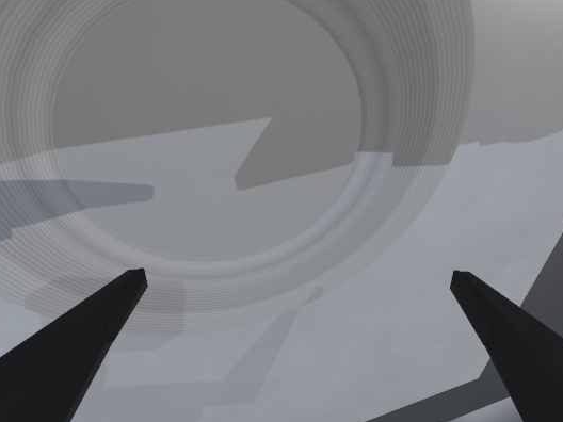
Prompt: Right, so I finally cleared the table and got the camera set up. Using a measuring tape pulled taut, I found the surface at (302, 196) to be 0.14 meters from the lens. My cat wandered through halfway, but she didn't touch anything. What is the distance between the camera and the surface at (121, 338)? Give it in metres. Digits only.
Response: 0.17

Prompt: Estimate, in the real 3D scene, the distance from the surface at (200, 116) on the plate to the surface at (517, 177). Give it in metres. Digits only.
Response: 0.161

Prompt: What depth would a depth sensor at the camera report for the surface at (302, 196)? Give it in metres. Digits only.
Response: 0.14

